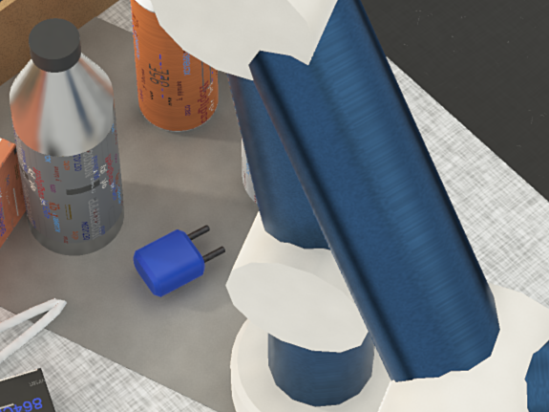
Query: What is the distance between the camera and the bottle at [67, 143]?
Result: 4.8 feet
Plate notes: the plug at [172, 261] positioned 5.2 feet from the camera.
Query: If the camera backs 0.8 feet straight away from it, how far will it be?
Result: 6 feet
